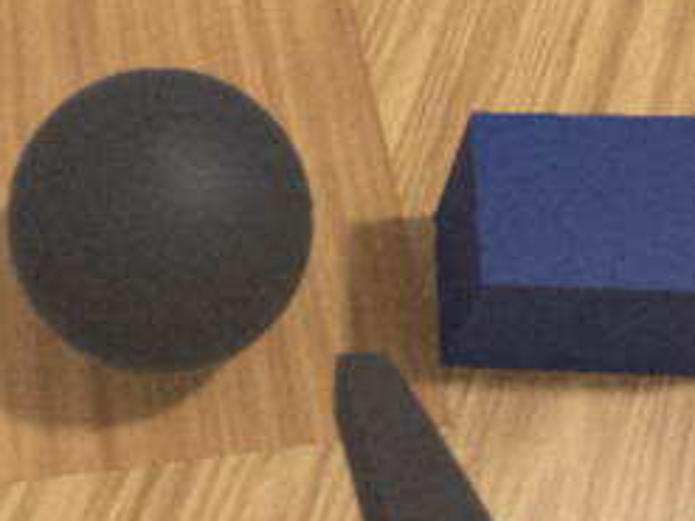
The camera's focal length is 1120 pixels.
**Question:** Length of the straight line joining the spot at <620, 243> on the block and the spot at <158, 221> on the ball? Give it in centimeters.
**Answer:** 9.5

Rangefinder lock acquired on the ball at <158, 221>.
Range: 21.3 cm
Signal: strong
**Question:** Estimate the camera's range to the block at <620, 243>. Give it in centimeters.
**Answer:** 24.4

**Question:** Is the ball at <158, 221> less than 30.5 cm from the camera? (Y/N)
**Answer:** Y

